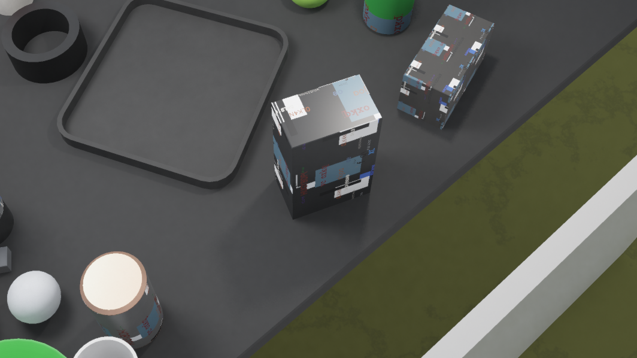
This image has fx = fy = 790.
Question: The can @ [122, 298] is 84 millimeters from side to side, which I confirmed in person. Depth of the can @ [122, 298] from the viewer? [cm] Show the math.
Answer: Real span ≈ 8.4 cm (your figure)
Opposite edges: (94, 317), (150, 283)
Apparent span = √((150 − 94)² + (317 − 283)²) = 66 px
Depth = focal length × real span / apparent span = 790 × 8.4 / 66 = 100.5 cm
